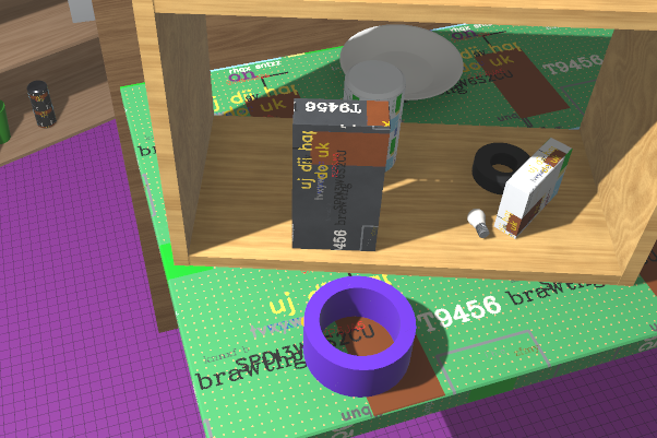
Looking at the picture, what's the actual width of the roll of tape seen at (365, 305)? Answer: 4 inches
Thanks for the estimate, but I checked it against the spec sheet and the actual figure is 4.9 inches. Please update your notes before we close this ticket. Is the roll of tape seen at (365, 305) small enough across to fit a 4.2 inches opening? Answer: No
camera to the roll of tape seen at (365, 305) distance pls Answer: 38.5 inches
